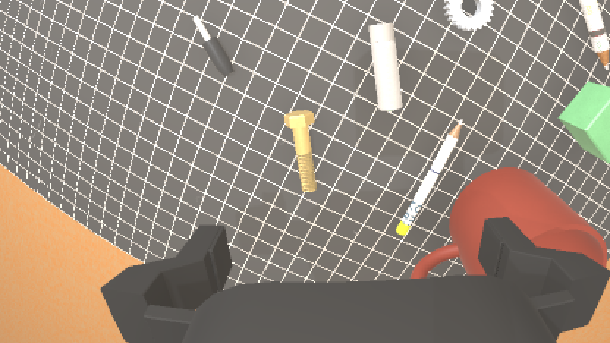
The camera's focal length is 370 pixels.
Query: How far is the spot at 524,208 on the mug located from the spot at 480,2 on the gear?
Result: The direct distance between the spot at 524,208 on the mug and the spot at 480,2 on the gear works out to 12.1 cm.
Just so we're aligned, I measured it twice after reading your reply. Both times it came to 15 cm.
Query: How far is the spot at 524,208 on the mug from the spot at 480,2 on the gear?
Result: From the spot at 524,208 on the mug to the spot at 480,2 on the gear it is 15 cm.
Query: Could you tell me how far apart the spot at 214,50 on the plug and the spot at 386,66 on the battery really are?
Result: The straight-line distance between the spot at 214,50 on the plug and the spot at 386,66 on the battery is 12.5 cm.
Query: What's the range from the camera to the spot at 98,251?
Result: The spot at 98,251 sits 152.9 cm from the camera.
